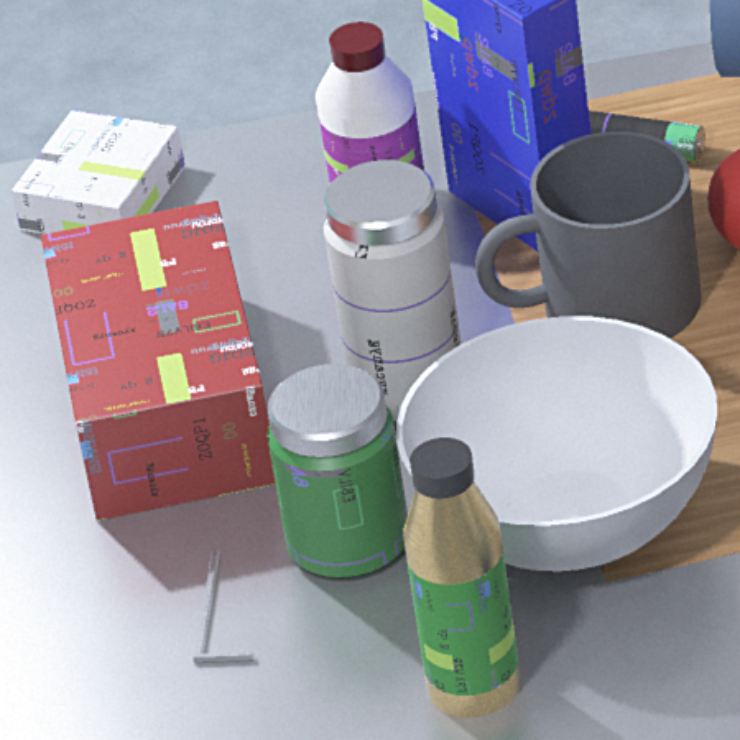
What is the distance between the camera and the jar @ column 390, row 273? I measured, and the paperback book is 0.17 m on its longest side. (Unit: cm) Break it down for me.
True size ≈ 12.2 cm
Opposite edges: (373, 161), (409, 387)
Size in the image = √((409 - 373)² + (387 - 161)²) = 229 px
Focal length ≈ 4520 px
Distance from the camera = focal length × true size / size in the image = 4520 × 12.2 / 229 = 240.8 cm
